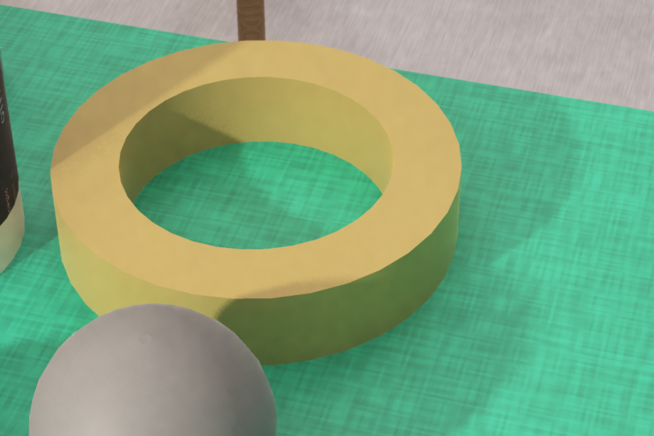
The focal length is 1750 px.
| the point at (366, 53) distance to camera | 190.1 cm. |
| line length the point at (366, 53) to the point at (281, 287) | 147.1 cm. |
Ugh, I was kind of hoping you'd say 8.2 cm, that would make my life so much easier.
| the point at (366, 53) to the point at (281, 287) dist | 147.1 cm. |
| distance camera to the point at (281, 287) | 44.4 cm. |
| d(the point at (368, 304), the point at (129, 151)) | 8.9 cm. |
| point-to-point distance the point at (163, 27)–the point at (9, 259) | 147.3 cm. |
